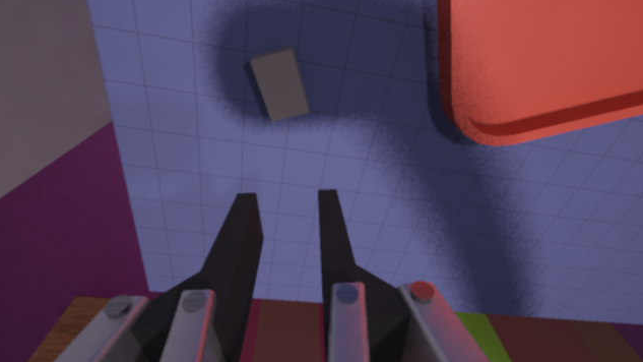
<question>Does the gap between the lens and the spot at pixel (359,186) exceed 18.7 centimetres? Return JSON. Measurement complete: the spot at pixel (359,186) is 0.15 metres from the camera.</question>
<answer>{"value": false}</answer>
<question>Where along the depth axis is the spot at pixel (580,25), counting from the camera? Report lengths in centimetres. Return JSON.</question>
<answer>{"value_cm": 11.1}</answer>
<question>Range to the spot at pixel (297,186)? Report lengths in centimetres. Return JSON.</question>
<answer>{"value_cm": 14.8}</answer>
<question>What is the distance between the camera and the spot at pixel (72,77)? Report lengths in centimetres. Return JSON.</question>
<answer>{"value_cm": 30.2}</answer>
